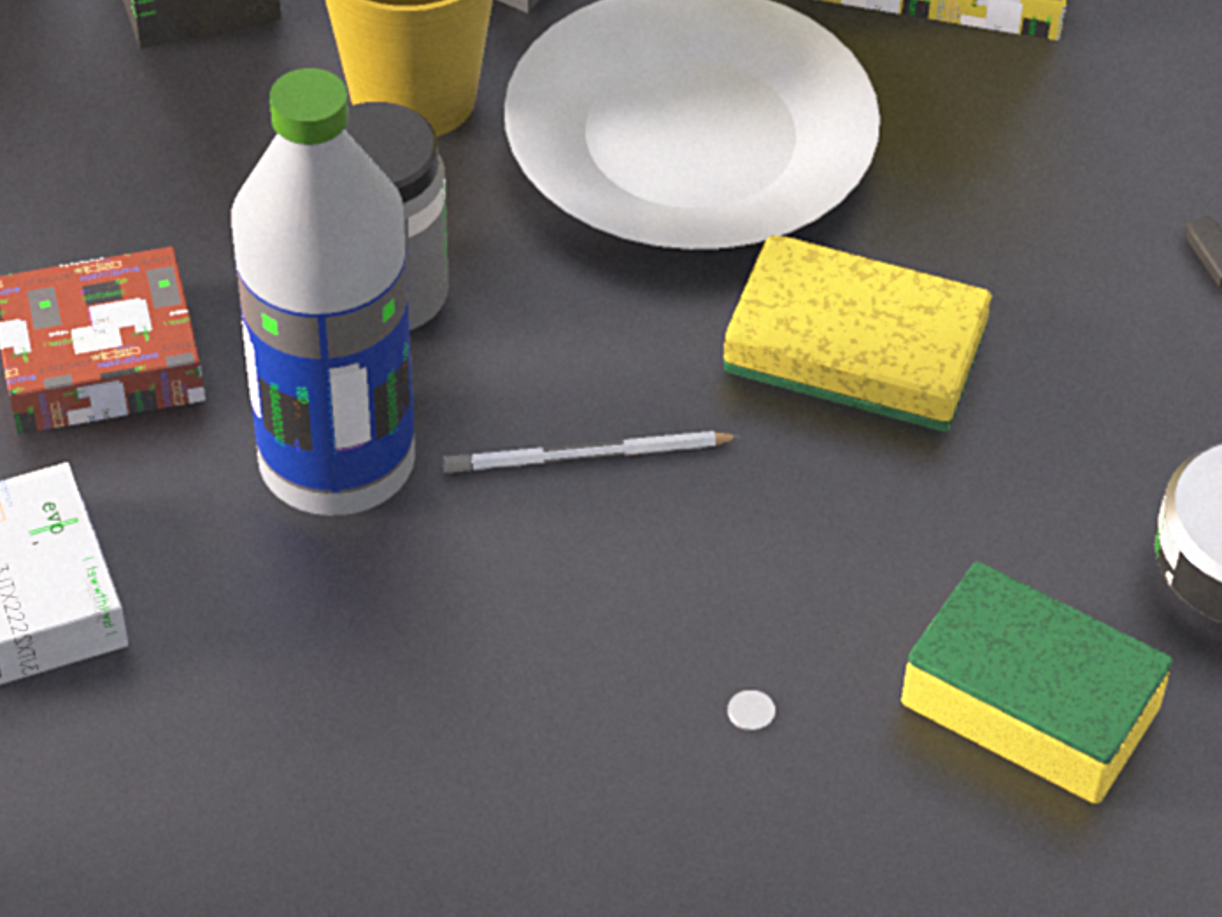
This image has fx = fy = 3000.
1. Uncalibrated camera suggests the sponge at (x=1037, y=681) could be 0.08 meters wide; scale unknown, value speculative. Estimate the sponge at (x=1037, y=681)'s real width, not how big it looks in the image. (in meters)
0.07
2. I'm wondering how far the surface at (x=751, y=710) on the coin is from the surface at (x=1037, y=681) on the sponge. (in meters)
0.12
